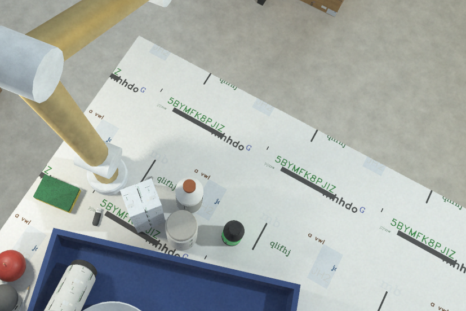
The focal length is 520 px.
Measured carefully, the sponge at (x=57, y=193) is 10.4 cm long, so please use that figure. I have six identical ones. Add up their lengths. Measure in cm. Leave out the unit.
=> 62.4
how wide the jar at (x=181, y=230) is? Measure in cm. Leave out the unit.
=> 7.2
